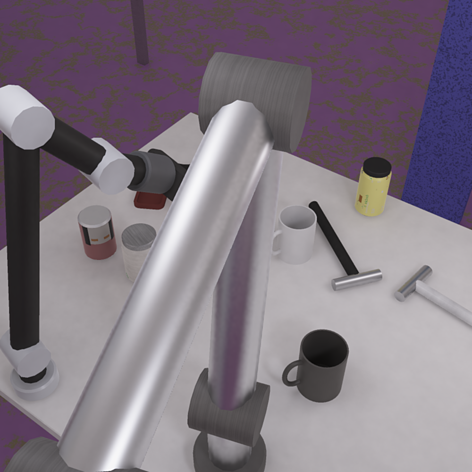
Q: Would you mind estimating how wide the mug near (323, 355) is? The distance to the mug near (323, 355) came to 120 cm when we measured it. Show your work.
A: Depth ≈ 120.0 cm, as given
Edges: (299, 352), (343, 378)
Span in pixels = √((343 − 299)² + (378 − 352)²) = 51 px
Focal length ≈ 650 px
Actual span = depth × span in pixels ÷ focal length = 120.0 × 51 ÷ 650 = 9.4 cm
